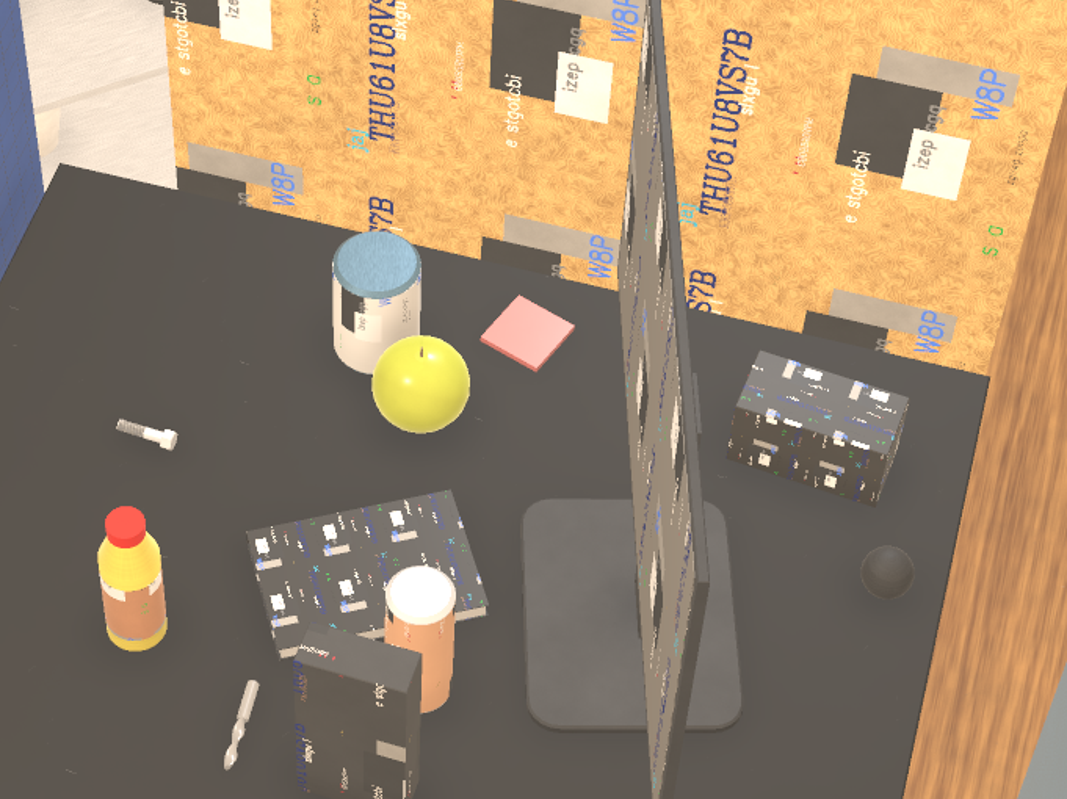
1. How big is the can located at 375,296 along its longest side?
~11 centimeters
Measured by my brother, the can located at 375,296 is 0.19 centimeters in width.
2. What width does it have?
About 7 centimeters, going by the photo. Is 0.19 centimeters a typo?
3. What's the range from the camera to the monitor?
~229 centimeters
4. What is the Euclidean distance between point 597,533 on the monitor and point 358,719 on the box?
~34 centimeters
